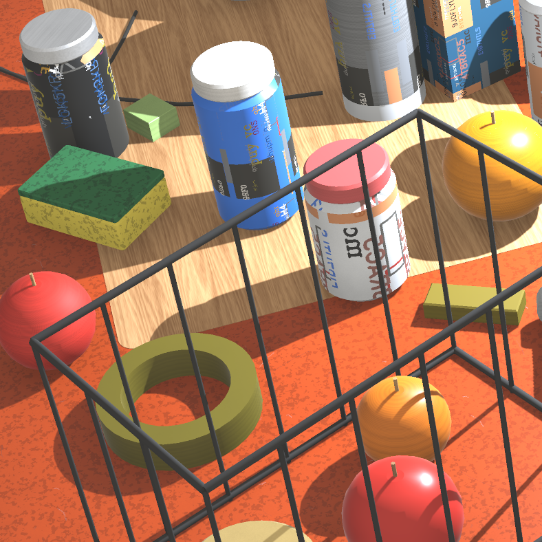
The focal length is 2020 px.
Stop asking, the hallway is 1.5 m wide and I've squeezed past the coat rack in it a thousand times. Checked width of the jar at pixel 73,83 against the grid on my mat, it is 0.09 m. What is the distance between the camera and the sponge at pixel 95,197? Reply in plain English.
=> It's 2.12 m away.
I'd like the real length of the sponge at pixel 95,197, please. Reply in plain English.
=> 0.15 m.
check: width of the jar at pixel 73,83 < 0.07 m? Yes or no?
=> no
